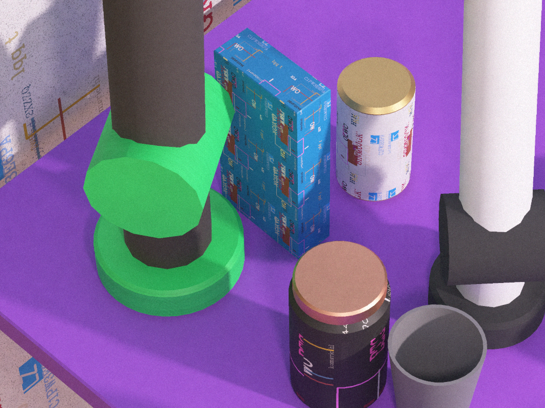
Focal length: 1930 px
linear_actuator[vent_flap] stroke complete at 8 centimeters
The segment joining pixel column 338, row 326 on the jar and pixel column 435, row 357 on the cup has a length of 11 centimeters.
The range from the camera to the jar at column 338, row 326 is 146 centimeters.
